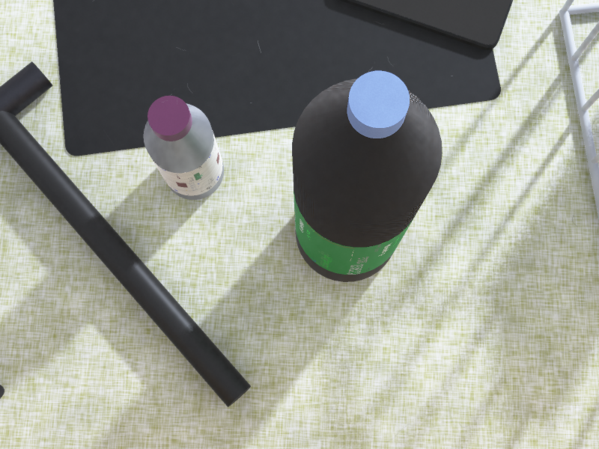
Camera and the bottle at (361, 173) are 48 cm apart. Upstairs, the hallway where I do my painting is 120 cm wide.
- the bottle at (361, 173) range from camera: 48 cm
